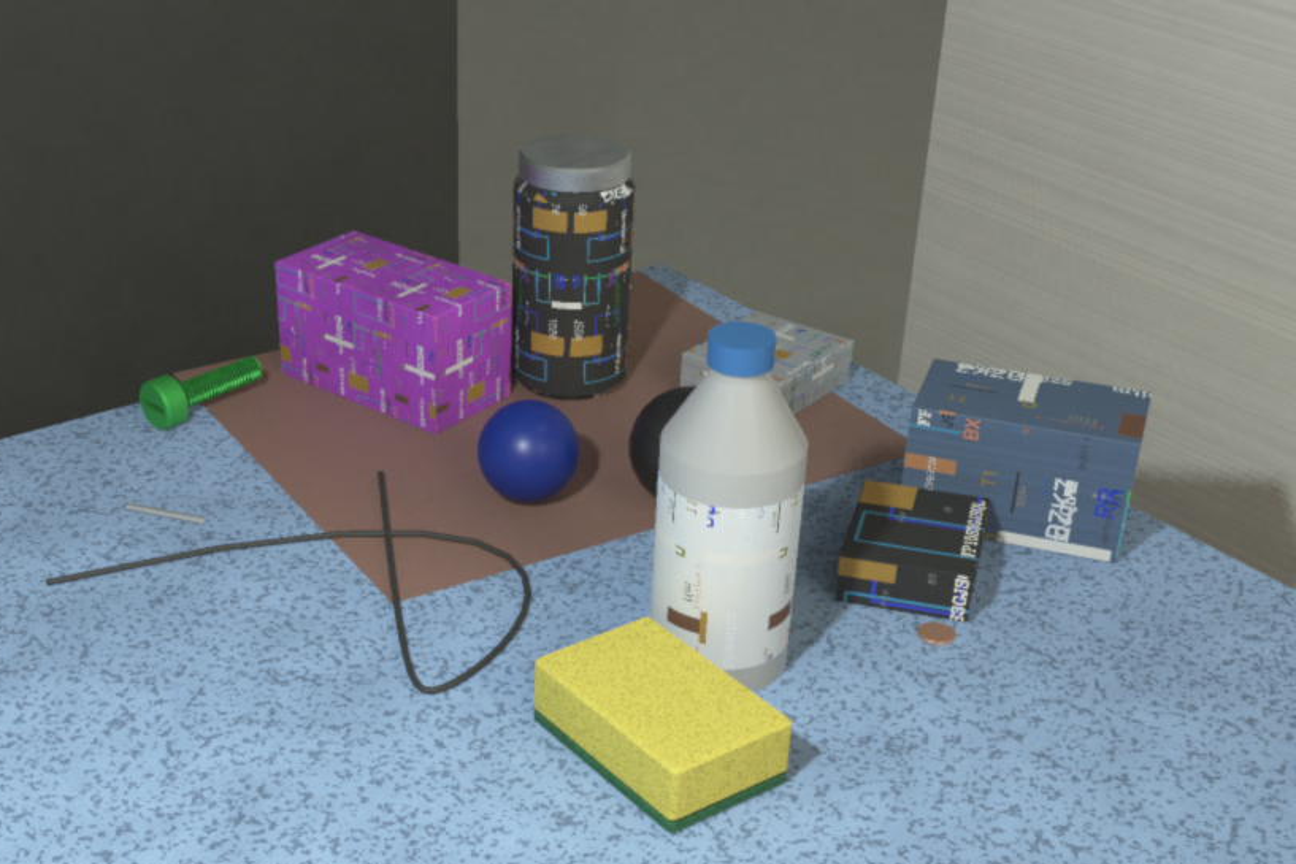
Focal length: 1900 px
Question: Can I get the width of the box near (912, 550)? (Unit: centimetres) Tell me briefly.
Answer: It measures about 6.6 centimeters.

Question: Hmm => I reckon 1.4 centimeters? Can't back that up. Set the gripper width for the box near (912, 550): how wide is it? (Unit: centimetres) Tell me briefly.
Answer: 6.6 centimeters

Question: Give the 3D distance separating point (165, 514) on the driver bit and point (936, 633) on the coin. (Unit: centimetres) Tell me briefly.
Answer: 41.6 centimeters or so.

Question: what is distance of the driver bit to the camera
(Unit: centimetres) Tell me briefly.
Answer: I'd say 104.2 centimeters.

